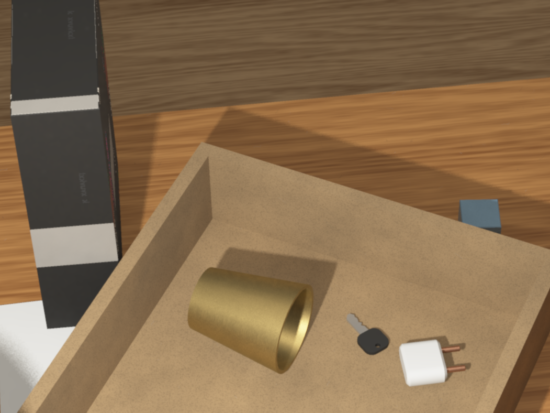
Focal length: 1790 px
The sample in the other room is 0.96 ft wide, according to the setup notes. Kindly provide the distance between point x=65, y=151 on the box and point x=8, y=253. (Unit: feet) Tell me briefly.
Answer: Around 0.7 ft, point to point.
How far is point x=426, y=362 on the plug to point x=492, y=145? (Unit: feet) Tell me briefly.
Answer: Looks like 0.8 ft.
